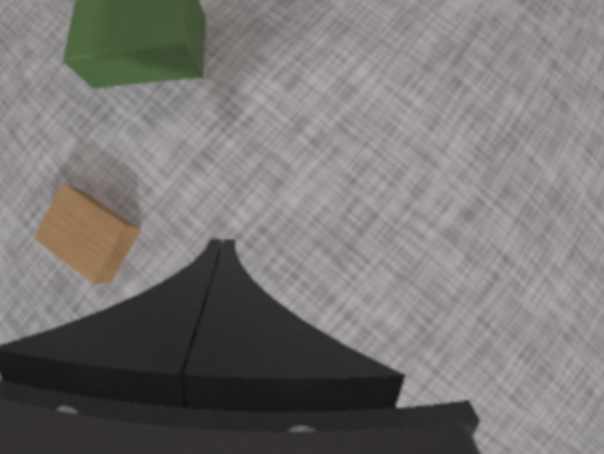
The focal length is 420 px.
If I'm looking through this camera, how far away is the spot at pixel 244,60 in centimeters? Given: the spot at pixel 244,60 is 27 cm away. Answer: 27 cm
